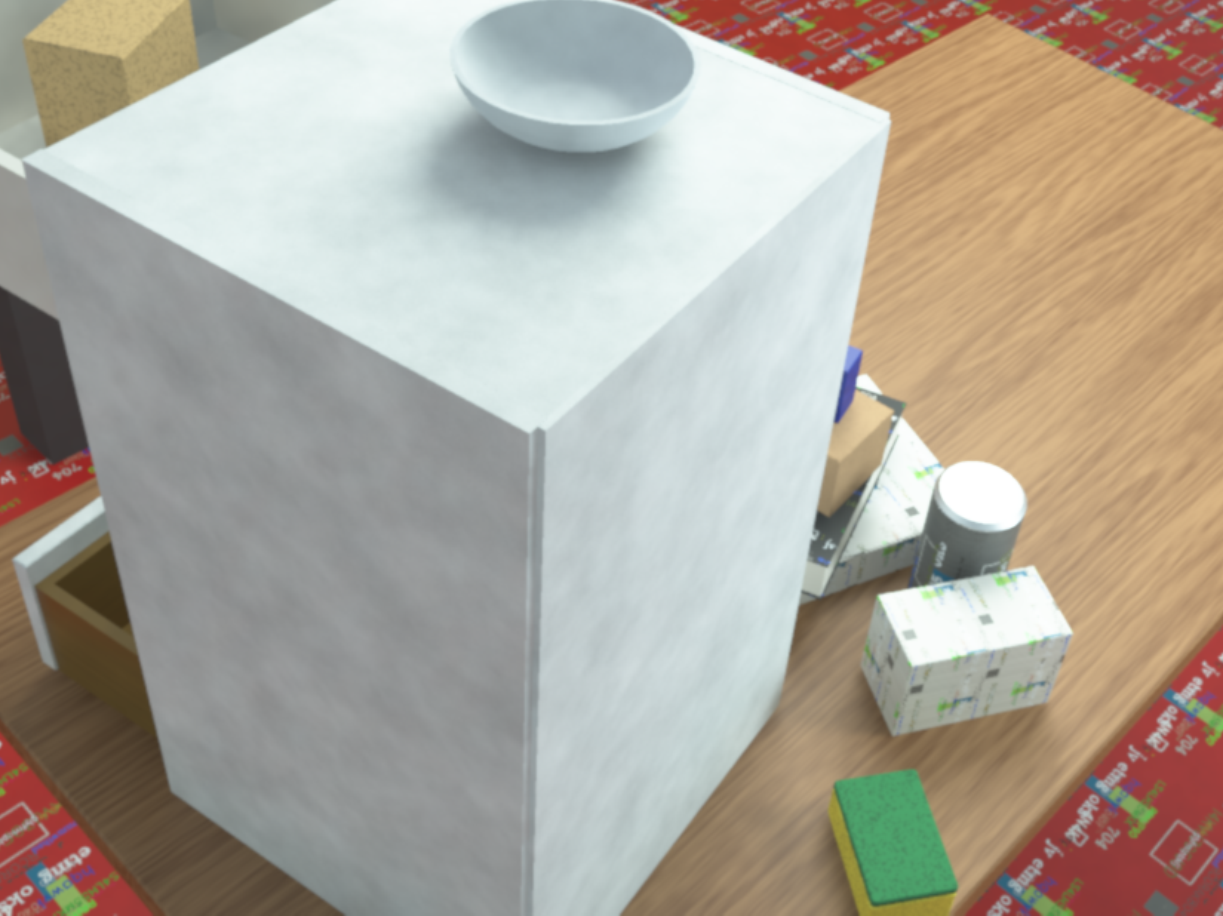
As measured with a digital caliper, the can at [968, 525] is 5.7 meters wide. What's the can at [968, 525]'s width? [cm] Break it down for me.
5.7 meters can't be right, so I'll go by the picture.
Depth: about 107.7 cm
Edge pixels: (926, 521), (1015, 544)
Size in pixels = sqrt((1015 - 926)^2 + (544 - 521)^2) = 92 px
Focal length: about 1550 px
Physical size = depth * size in pixels / focal length = 107.7 * 92 / 1550 = 6.4 cm
